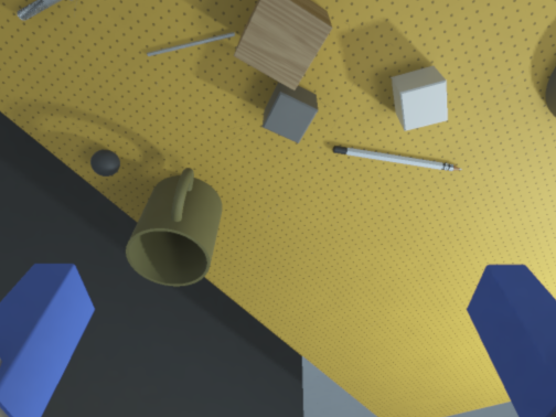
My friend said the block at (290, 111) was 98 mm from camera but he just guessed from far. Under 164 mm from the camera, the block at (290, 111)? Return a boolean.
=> False
